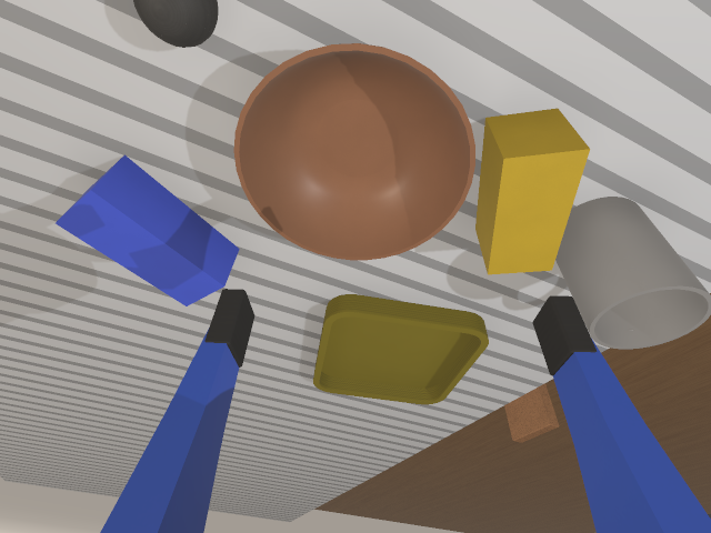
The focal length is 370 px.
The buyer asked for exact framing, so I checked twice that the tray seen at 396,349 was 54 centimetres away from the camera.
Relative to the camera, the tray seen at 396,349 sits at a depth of 54 centimetres.
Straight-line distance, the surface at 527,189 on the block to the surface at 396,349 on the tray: 33.3 centimetres.
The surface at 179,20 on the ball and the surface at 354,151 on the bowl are 15.1 centimetres apart.
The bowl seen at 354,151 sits 31.6 centimetres from the camera.
